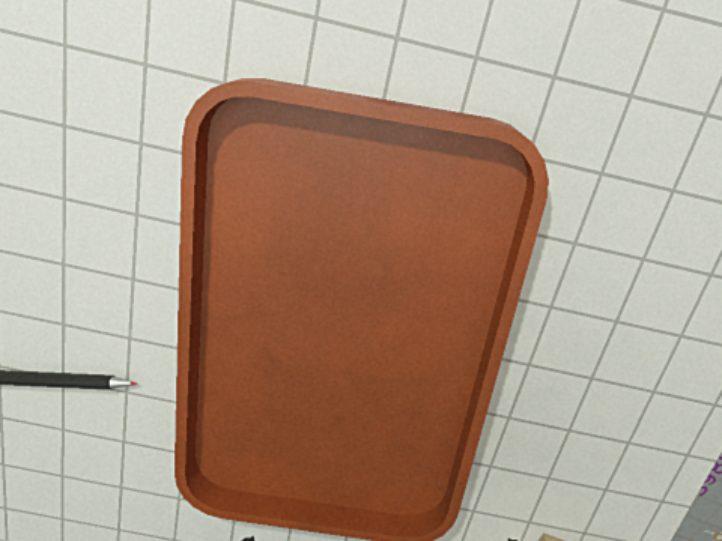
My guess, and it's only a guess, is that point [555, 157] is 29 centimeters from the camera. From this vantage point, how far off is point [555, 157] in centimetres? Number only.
22.8
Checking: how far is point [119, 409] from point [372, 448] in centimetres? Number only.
12.4
